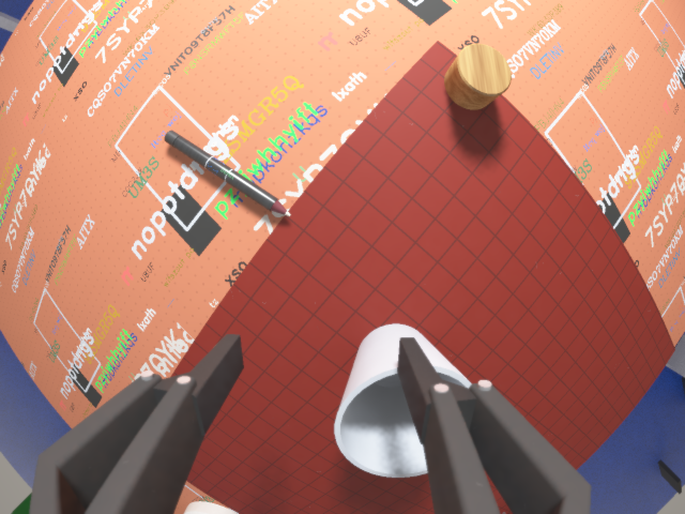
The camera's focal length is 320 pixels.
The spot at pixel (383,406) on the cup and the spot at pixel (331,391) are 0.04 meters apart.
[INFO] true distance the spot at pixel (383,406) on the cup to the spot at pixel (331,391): 0.04 meters
